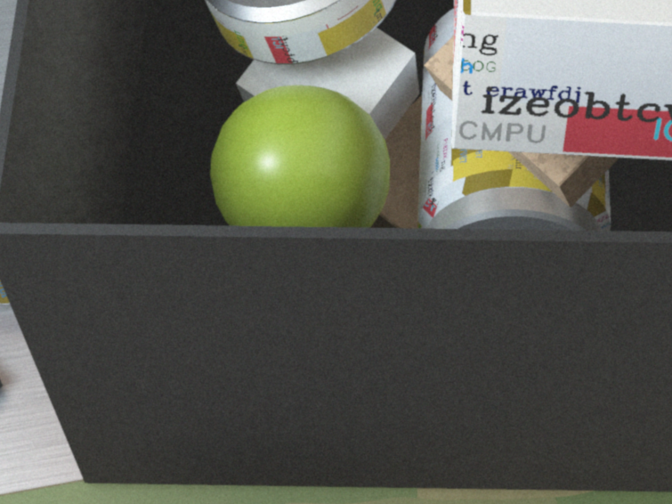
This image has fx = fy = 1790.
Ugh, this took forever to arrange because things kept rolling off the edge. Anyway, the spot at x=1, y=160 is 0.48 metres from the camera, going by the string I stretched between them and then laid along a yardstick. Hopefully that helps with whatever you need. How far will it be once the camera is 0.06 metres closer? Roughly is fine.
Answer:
0.42 metres.
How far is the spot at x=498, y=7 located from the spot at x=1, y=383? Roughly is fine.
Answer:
0.25 metres.
